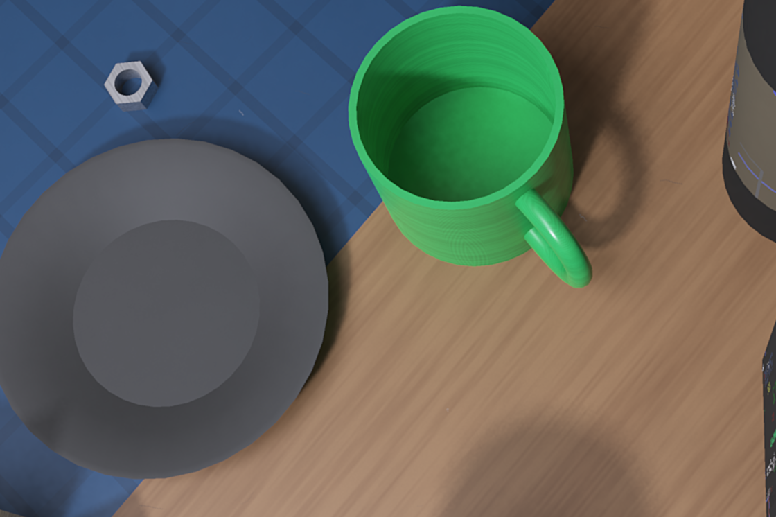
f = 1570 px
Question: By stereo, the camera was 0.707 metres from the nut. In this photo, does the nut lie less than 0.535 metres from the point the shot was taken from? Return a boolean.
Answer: false

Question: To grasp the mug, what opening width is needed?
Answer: 0.08 metres

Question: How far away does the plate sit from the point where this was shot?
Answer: 0.677 metres

